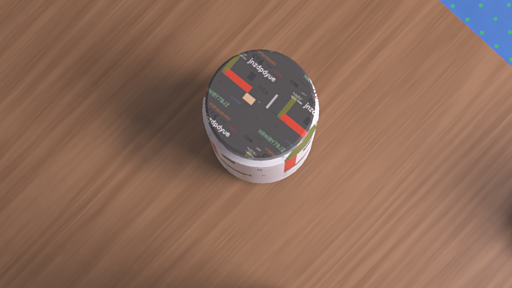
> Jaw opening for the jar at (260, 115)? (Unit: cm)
roughly 8.4 centimetres
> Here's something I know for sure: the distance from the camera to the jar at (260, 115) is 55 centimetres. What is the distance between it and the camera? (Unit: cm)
55 centimetres
